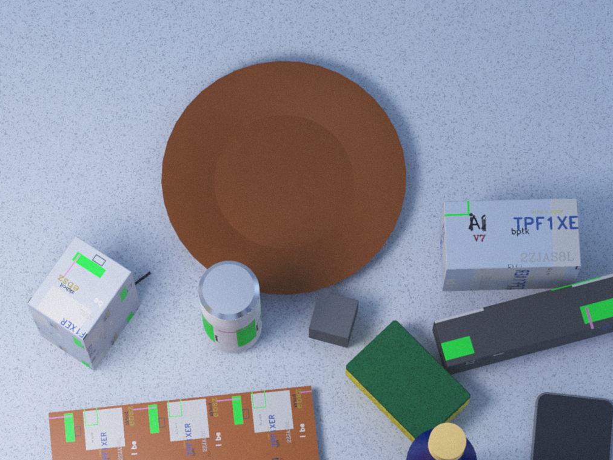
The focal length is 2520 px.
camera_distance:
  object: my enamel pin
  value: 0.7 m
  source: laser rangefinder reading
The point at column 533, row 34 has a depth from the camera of 2.4 m.
